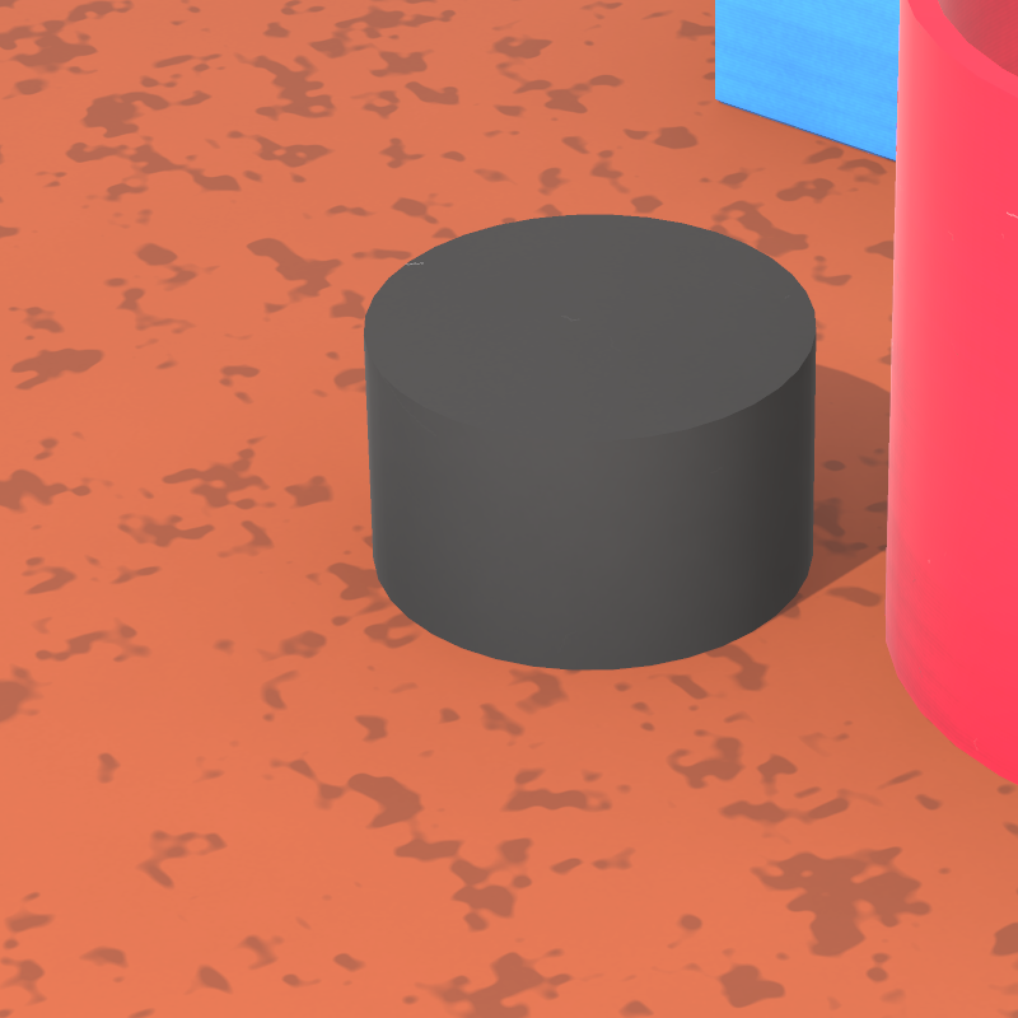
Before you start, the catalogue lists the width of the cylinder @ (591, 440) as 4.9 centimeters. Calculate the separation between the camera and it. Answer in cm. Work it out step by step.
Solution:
True size ≈ 4.9 cm (your figure)
Opposite edges: (368, 442), (813, 442)
Size in the image = 813 - 368 = 445 px
Focal length ≈ 4840 px
Depth = focal length × true size / size in the image = 4840 × 4.9 / 445 = 53.3 cm
